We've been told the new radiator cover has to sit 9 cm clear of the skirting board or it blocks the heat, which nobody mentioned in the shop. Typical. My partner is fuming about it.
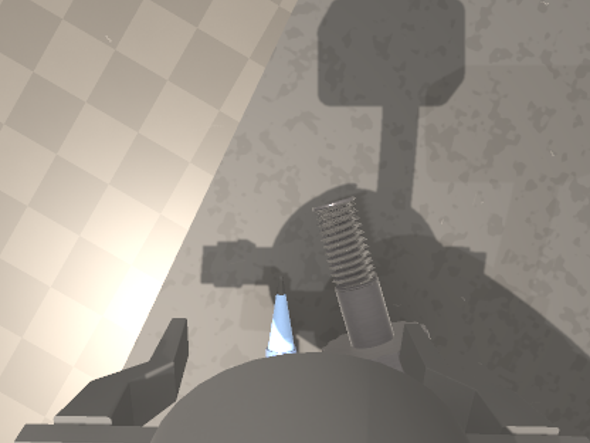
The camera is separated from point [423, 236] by 23 cm.
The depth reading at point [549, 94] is 23 cm.
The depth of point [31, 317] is 22 cm.
